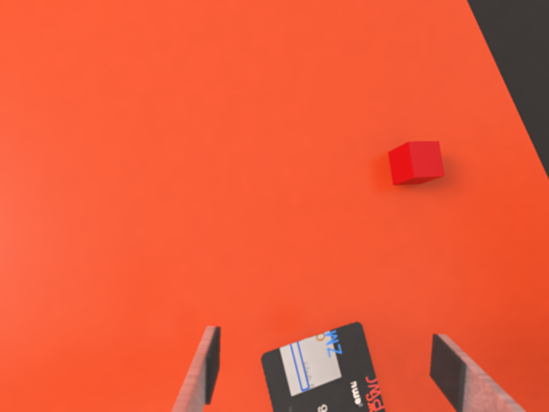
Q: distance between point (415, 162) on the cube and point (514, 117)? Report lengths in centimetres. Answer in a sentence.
Taking depth into account, point (415, 162) on the cube and point (514, 117) are 10.1 cm apart.
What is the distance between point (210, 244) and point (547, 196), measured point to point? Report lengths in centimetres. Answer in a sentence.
The direct distance between point (210, 244) and point (547, 196) works out to 21.3 cm.
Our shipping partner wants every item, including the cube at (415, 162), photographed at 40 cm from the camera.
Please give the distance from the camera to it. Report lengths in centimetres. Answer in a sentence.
The cube at (415, 162) sits 20.9 cm from the camera.
